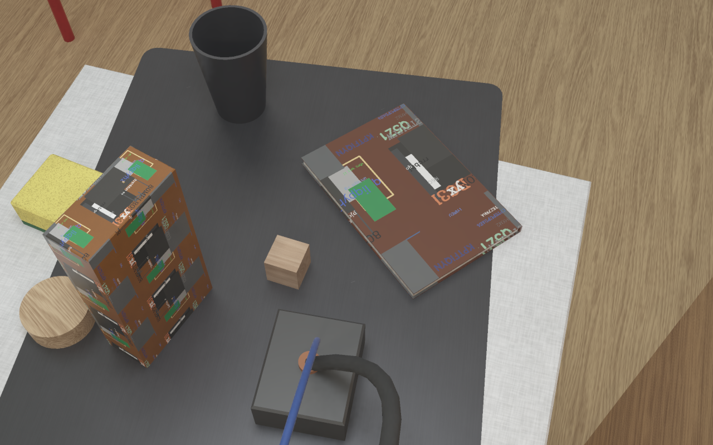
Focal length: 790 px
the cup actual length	115mm
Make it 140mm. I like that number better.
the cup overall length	115mm
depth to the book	744mm
